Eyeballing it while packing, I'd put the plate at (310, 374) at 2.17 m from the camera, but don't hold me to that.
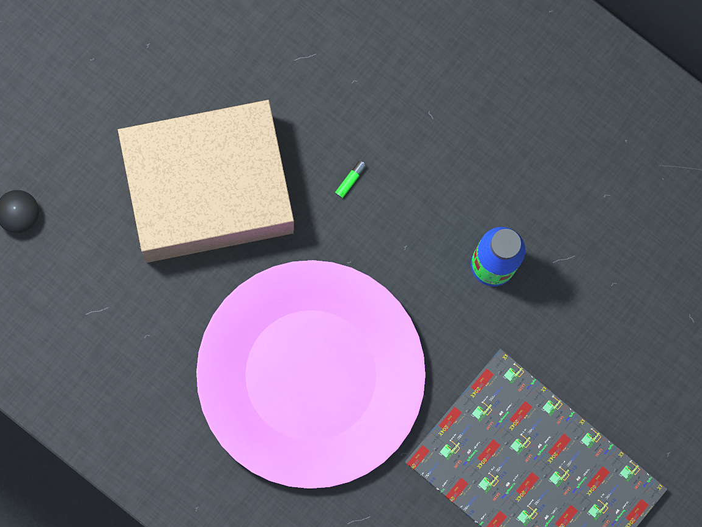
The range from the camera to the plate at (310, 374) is 2.34 m.
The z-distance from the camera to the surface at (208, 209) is 2.29 m.
